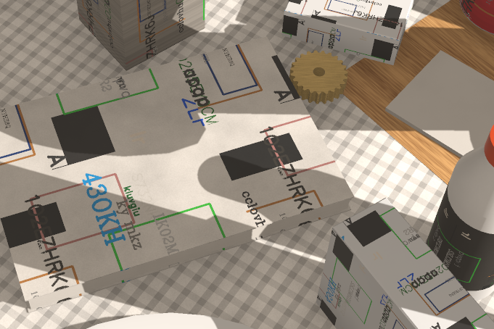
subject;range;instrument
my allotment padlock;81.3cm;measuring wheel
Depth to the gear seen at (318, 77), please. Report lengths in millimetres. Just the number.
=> 711
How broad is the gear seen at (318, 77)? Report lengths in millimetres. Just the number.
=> 41
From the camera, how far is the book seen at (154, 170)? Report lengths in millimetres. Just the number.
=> 656
